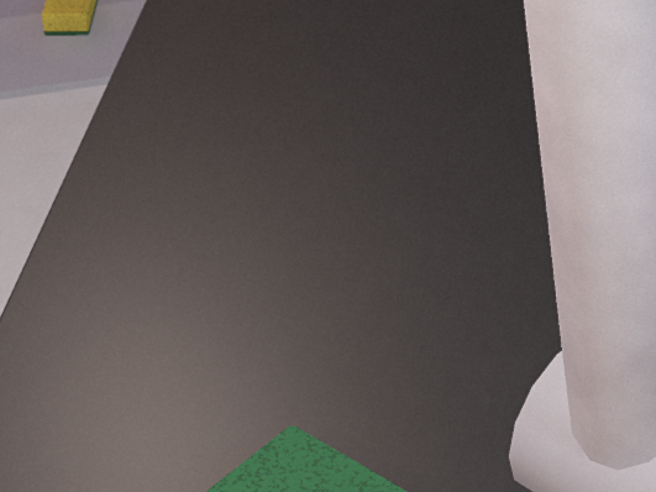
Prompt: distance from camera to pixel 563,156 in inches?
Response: Roughly 30.6 inches from the viewpoint.

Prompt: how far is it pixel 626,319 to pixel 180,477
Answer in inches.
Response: They're about 12.8 inches apart.

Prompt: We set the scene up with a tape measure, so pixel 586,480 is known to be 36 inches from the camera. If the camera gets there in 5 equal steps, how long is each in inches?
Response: That comes to 7.2 inches.

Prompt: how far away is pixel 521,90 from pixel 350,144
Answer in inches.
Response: It comes to 5 inches.

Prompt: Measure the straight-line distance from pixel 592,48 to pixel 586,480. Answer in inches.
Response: It comes to 9.9 inches.

